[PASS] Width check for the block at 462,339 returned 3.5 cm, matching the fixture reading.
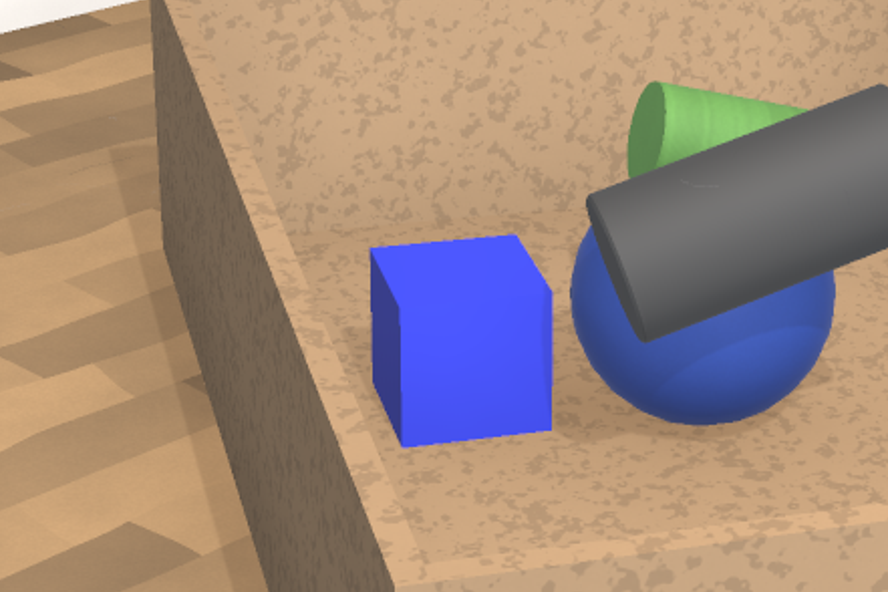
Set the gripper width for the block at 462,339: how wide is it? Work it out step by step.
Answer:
Real span ≈ 3.5 cm (as stated)
Answer: 3.5 cm
